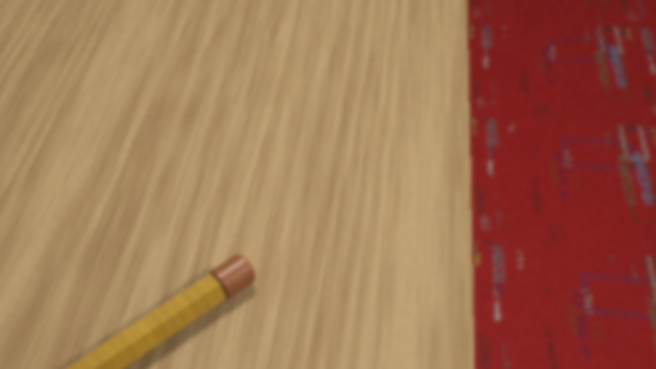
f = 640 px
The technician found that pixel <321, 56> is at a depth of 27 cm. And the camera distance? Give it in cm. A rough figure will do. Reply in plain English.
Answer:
The depth is 27 cm.
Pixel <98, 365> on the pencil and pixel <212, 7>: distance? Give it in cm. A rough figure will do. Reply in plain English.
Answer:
It comes to 18 cm.
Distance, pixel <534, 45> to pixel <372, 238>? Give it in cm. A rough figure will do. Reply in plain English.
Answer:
152 cm
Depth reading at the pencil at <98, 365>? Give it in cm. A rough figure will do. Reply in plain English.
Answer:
16 cm.
